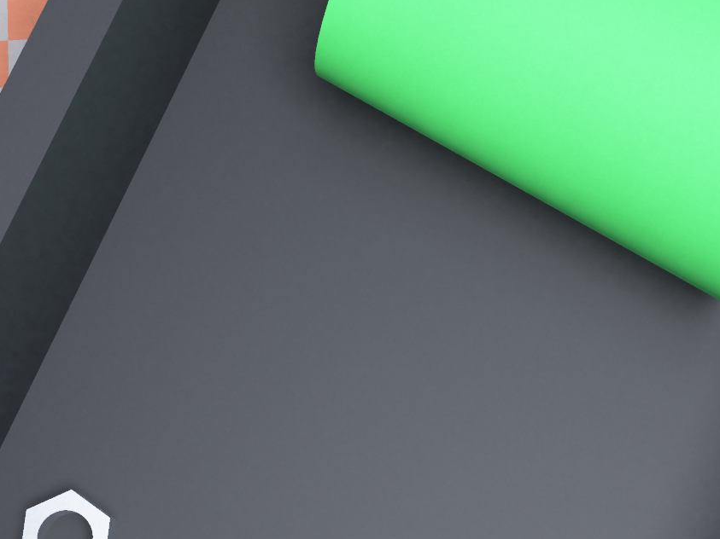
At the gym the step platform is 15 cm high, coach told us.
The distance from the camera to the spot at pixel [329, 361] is 39.5 cm.
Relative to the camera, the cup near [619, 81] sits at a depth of 33.6 cm.
